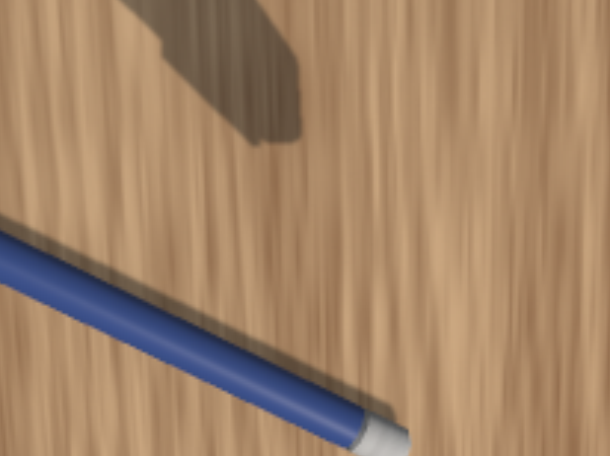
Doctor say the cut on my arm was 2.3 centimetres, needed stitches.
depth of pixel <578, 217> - 15.8 centimetres.
